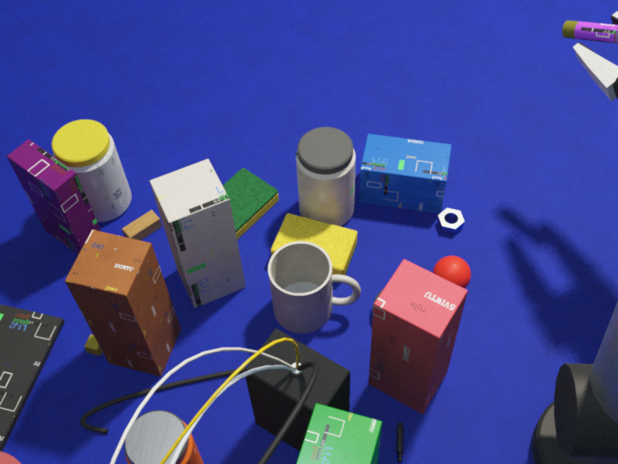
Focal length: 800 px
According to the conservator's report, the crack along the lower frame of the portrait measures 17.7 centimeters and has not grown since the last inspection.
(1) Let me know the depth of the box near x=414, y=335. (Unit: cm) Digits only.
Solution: 84.3
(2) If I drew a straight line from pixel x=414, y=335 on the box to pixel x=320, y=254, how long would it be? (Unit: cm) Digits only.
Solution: 21.5
